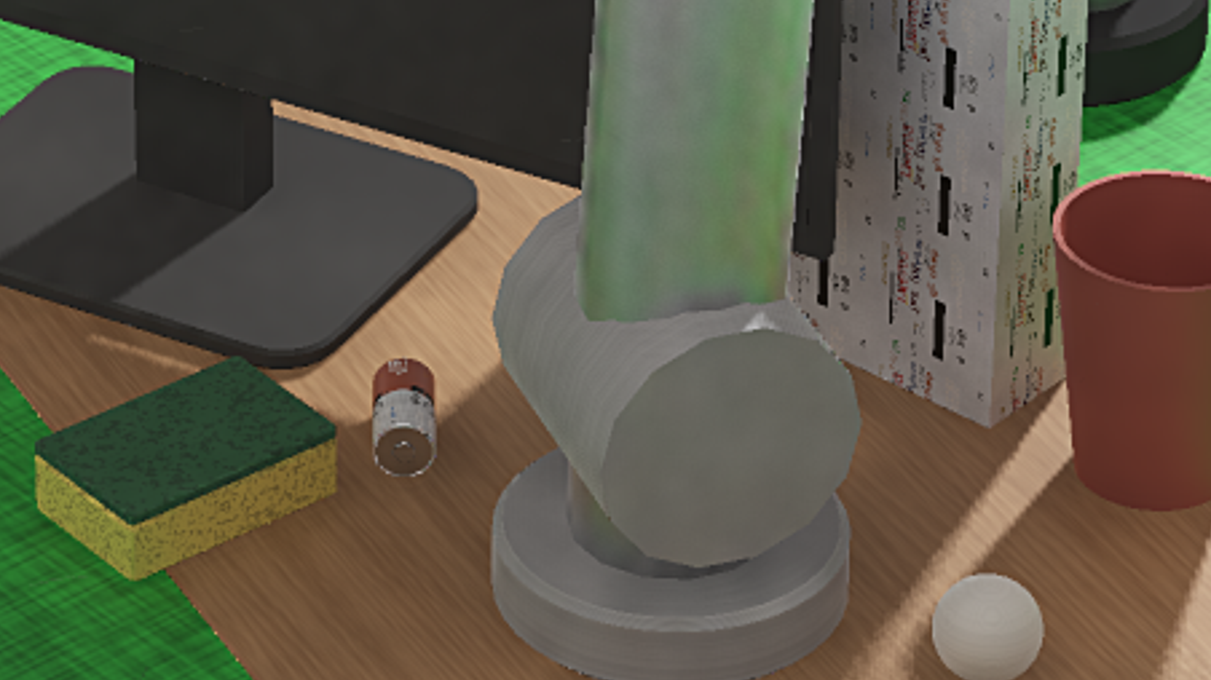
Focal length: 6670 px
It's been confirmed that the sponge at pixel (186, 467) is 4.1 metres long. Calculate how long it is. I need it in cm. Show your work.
4.1 metres can't be right, so I'll go by the picture.
Depth ≈ 270.1 cm
Opposite edges: (57, 523), (315, 412)
Size in pixels = √((315 - 57)² + (523 - 412)²) = 281 px
Actual size = depth · size in pixels / focal length = 270.1 · 281 / 6670 = 11.4 cm
